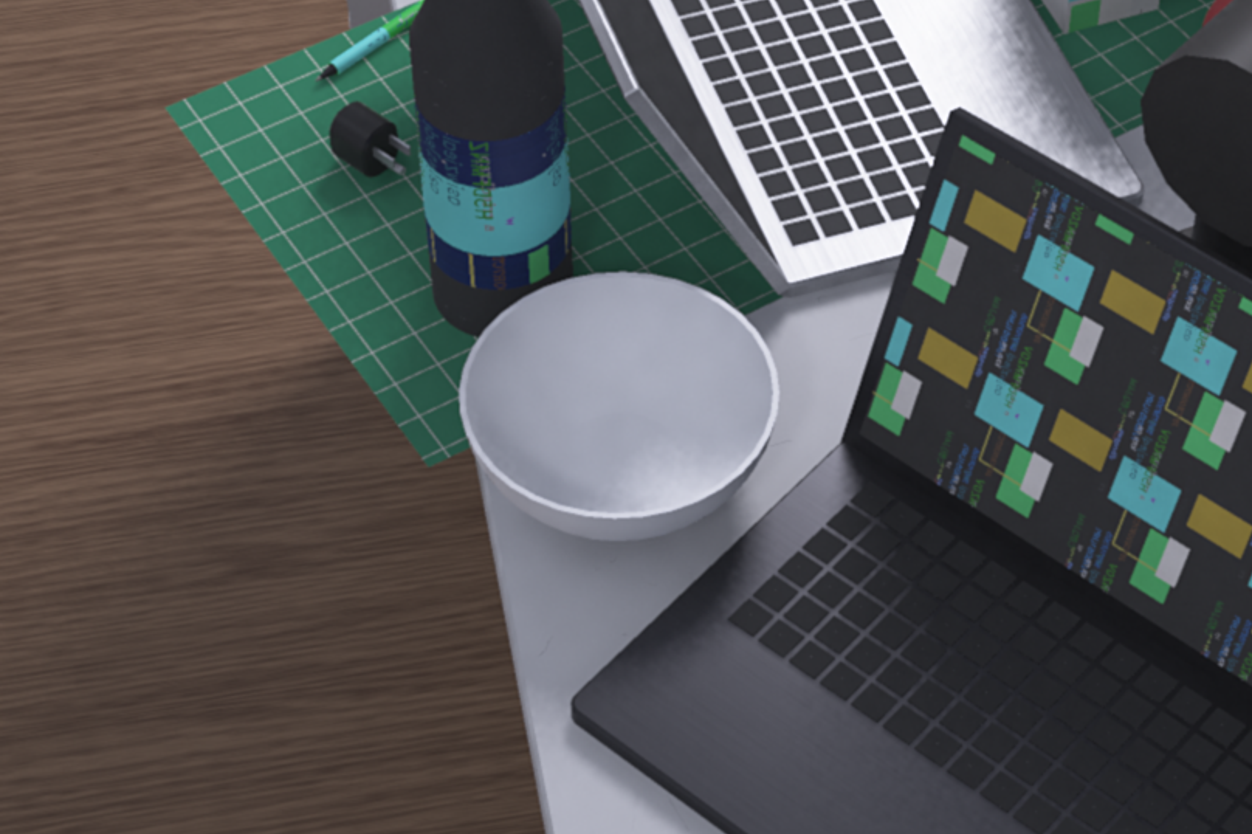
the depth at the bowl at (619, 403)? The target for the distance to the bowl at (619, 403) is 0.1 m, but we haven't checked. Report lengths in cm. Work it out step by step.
Physical size: about 15.9 cm
Edges: (460, 406), (777, 406)
Size in pixels = 777 - 460 = 317 px
Focal length: about 3150 px
Distance from the camera = focal length * physical size / size in pixels = 3150 * 15.9 / 317 = 158.0 cm
